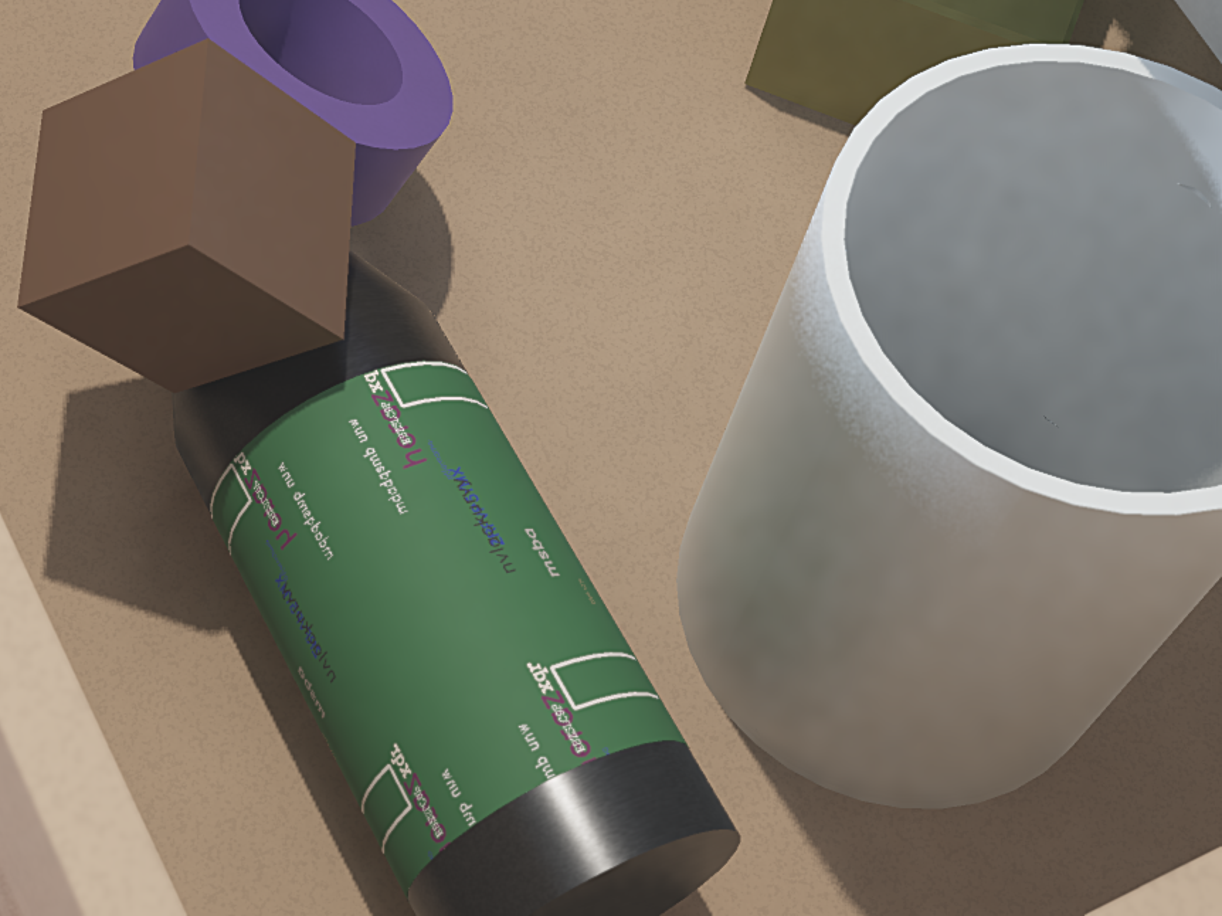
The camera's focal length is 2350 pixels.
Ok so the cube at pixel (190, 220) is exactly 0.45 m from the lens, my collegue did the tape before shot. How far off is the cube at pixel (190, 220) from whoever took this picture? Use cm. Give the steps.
Distance ≈ 45.0 cm, as given
Answer: 45.0 cm
